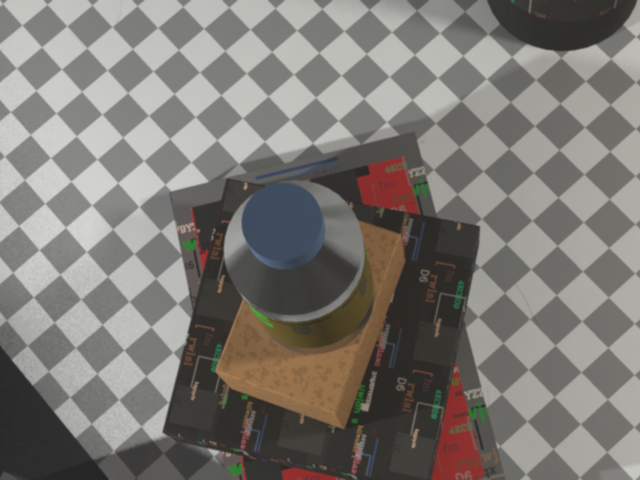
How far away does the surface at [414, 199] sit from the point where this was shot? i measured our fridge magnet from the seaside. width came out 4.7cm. About 70.8cm.
